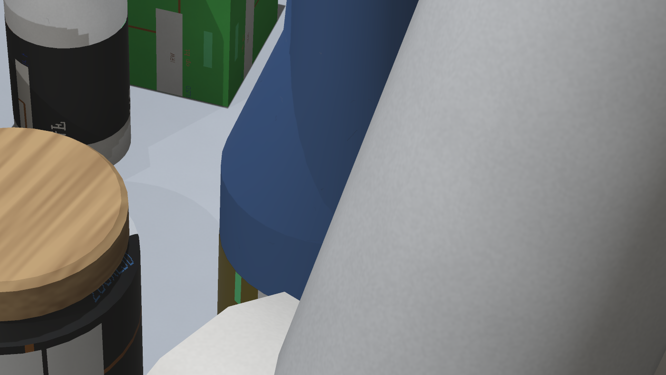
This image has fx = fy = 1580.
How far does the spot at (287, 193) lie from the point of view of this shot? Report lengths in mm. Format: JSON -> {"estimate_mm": 376}
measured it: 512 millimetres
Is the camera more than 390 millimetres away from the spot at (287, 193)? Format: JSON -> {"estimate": true}
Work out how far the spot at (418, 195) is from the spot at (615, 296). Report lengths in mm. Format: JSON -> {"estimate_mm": 43}
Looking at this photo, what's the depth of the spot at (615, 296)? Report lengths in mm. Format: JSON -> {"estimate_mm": 304}
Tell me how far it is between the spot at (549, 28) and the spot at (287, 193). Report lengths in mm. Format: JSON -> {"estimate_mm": 232}
